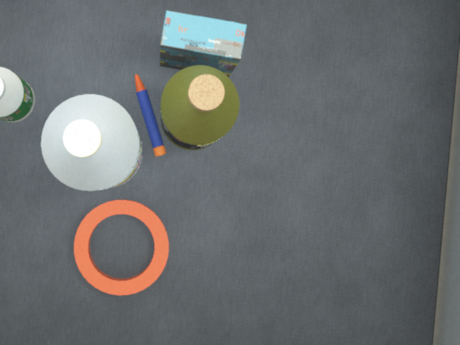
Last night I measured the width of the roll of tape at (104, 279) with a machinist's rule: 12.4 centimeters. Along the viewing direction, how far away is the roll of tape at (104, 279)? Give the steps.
Physical size ≈ 12.4 cm (your figure)
Opposite edges: (74, 247), (168, 247)
Size in pixels = 168 - 74 = 94 px
Focal length ≈ 870 px
Distance = focal length * physical size / size in pixels = 870 * 12.4 / 94 = 114.8 cm
